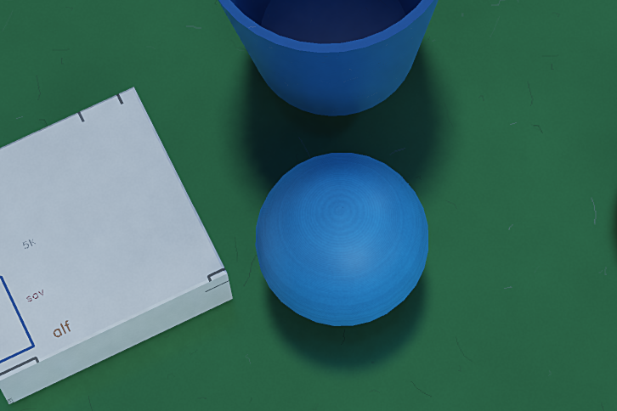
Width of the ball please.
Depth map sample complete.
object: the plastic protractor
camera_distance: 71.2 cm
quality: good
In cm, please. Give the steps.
Depth ≈ 86.0 cm
Edge pixels: (256, 239), (427, 239)
Apparent size = 427 − 256 = 171 px
Focal length ≈ 2660 px
Real size = depth × apparent size / focal length = 86.0 × 171 / 2660 = 5.5 cm
